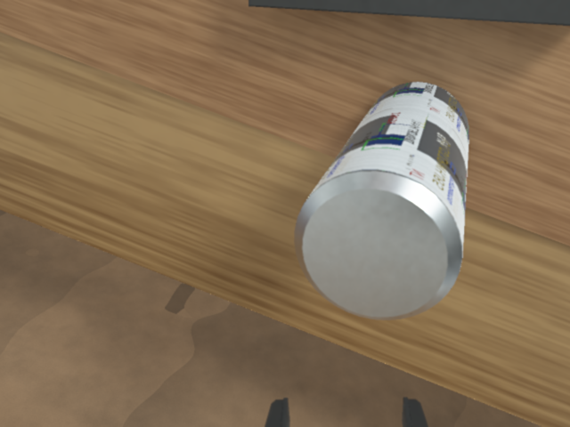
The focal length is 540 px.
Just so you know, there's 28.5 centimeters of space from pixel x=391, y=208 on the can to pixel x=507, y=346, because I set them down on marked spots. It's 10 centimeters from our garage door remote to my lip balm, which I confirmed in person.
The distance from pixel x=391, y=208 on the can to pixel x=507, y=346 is 28.5 centimeters.
